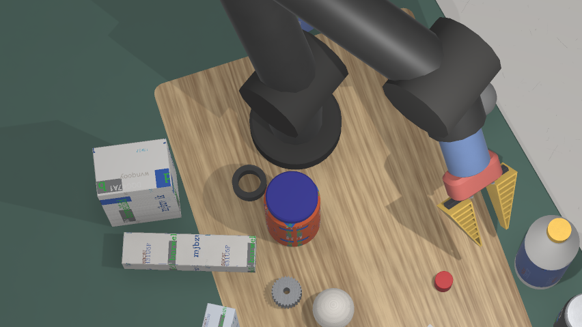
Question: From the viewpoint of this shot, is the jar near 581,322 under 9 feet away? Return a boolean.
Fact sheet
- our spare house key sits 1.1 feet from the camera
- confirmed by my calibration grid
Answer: true

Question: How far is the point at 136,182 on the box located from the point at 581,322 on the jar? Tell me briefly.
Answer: Roughly 2 feet.

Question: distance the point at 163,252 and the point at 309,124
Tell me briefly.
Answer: approx 1 foot

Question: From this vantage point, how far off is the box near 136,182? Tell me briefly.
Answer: Close to 7 feet.

